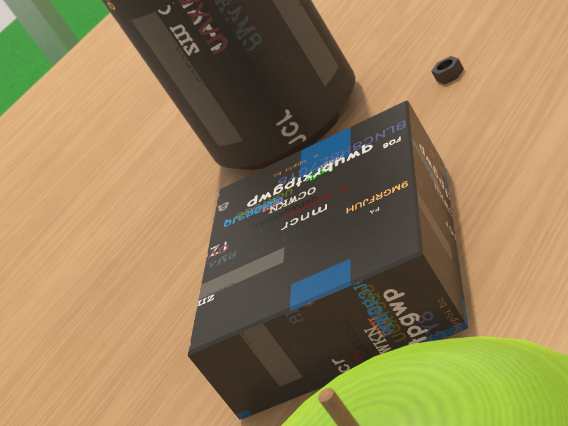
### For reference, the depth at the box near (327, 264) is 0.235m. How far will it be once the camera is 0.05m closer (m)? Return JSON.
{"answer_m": 0.185}

